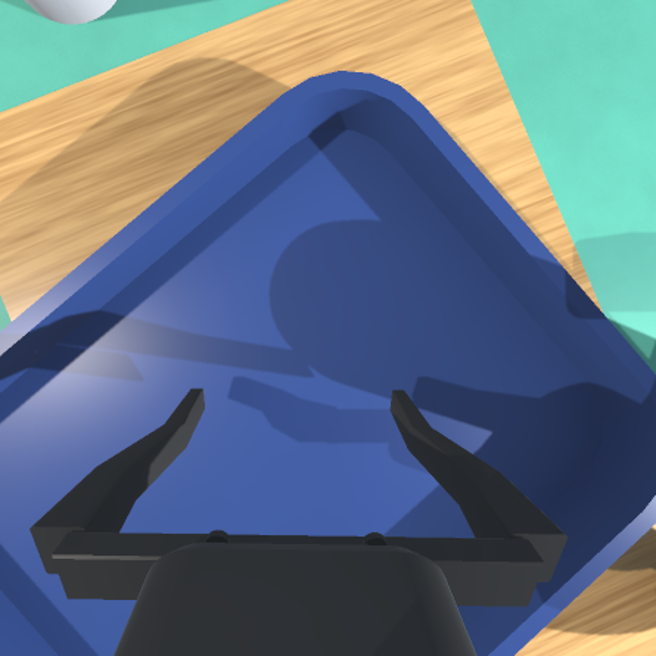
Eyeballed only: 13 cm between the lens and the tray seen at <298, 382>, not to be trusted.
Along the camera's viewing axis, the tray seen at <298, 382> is 16 cm out.
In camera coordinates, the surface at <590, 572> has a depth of 15 cm.
